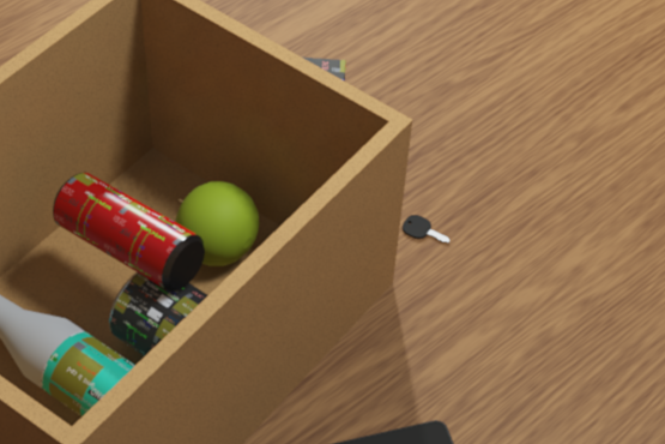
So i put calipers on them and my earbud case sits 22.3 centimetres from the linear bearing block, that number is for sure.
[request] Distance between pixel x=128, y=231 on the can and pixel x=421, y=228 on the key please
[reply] 31.2 centimetres
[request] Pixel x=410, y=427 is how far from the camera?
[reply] 123.8 centimetres
